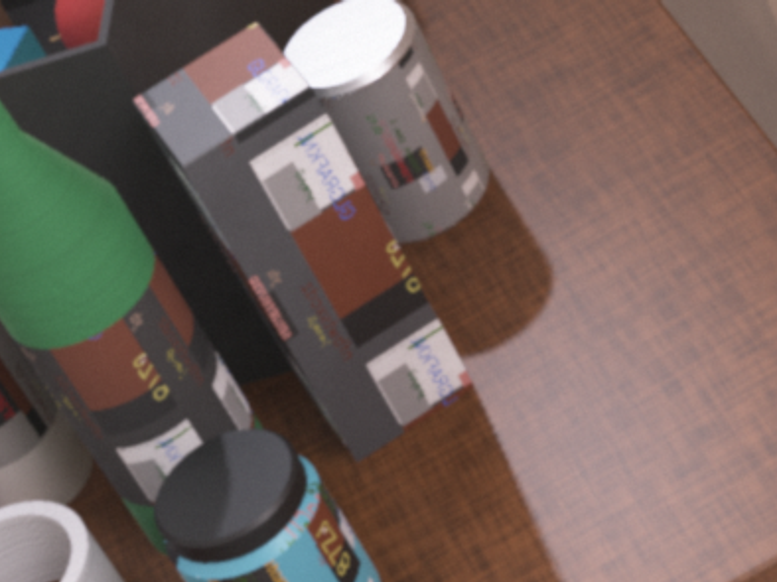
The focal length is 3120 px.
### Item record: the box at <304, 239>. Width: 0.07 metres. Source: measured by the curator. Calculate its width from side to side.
0.07 metres.

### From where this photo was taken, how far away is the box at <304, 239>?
Roughly 1.4 metres.

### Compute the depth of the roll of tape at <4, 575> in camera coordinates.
Roughly 1.49 metres.

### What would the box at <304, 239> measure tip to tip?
Roughly 0.2 metres.

